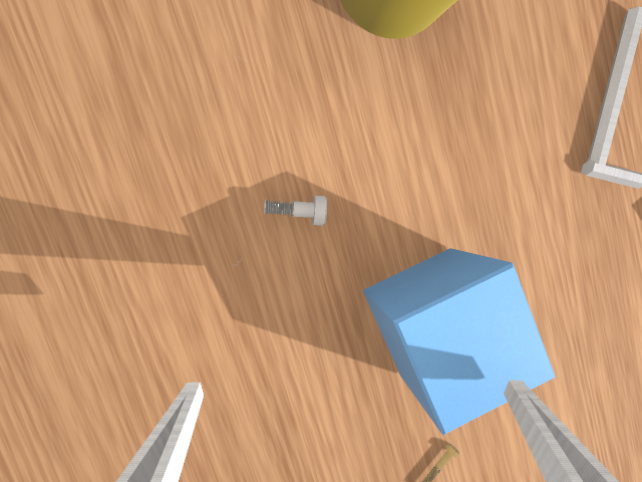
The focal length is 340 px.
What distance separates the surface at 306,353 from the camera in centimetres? approx. 14.4cm
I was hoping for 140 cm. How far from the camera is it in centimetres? approx. 14.4cm
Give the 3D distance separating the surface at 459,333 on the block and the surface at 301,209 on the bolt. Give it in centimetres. approx. 6.9cm
